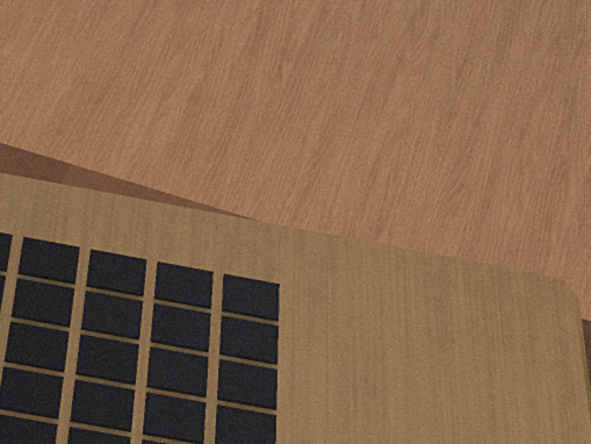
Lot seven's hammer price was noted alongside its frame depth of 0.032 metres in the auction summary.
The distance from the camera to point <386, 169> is 2.074 metres.
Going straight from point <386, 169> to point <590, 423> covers 1.346 metres.
